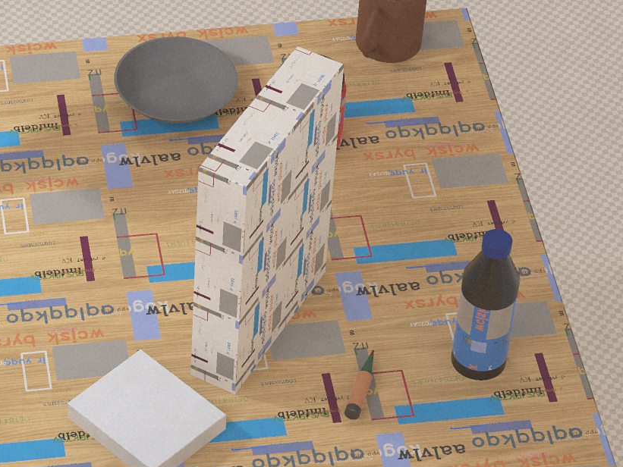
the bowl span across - 0.14 metres
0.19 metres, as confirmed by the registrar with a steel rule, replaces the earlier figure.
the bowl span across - 0.19 metres
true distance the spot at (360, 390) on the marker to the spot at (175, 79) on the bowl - 0.69 metres
